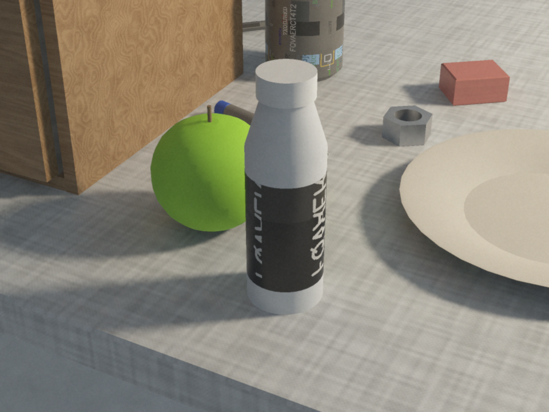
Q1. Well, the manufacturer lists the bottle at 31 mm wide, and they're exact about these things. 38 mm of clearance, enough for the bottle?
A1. yes

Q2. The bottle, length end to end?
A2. ~103 mm

